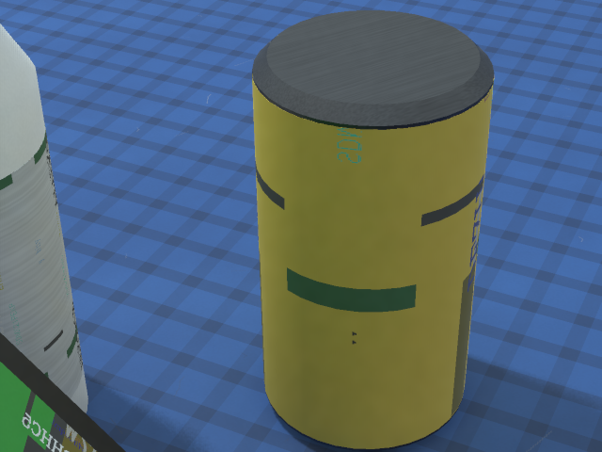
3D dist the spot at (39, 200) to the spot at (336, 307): 87 millimeters.
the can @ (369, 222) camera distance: 298 millimeters.
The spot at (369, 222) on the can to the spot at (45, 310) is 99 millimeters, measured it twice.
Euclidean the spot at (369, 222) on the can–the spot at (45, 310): 99 millimeters.
